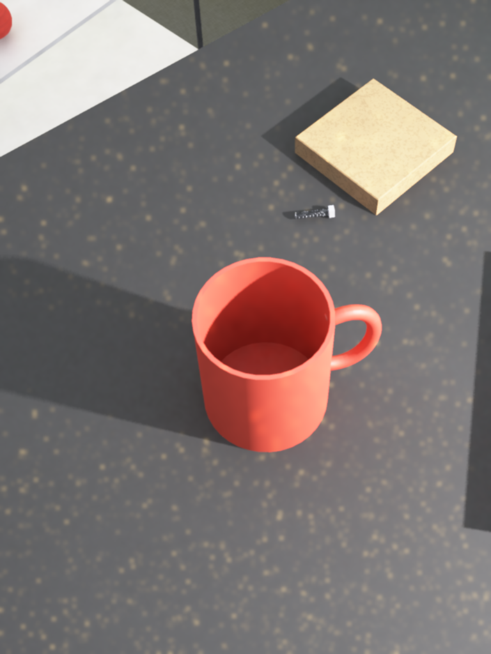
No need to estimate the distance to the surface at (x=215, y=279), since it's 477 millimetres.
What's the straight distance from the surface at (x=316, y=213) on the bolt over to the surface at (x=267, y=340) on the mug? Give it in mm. 97 millimetres
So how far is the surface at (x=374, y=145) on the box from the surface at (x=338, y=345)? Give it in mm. 142 millimetres
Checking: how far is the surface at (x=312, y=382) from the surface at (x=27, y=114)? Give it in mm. 1003 millimetres
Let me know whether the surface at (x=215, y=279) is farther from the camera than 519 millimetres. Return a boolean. false
